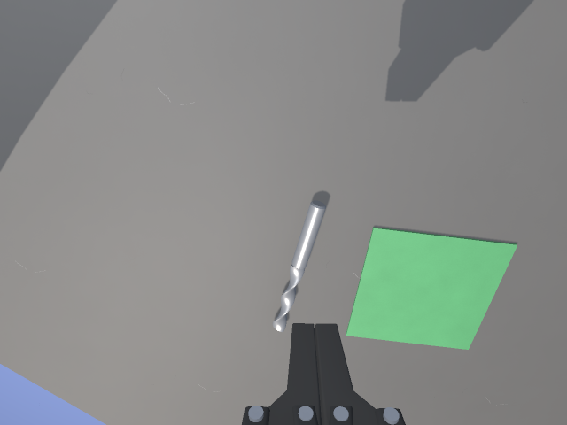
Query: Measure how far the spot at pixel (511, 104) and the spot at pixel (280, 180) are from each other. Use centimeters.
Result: 15.2 centimetres
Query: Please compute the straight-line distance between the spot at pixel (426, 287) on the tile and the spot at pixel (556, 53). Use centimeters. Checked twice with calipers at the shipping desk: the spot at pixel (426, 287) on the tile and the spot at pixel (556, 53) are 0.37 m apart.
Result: 37 centimetres
